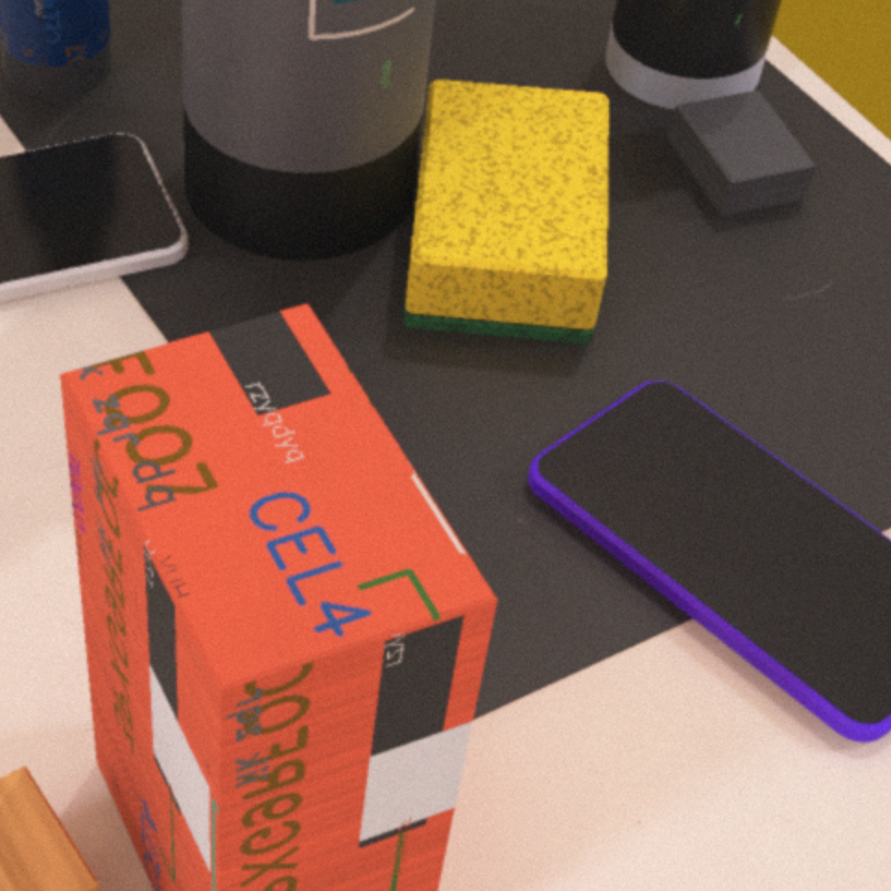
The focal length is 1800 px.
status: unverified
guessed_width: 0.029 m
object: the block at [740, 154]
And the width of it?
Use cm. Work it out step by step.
Depth ≈ 68.4 cm
Edge pixels: (697, 182), (782, 123)
Size in pixels = √((782 − 697)² + (182 − 123)²) = 103 px
Actual size = depth × size in pixels ÷ focal length = 68.4 × 103 ÷ 1800 = 3.9 cm
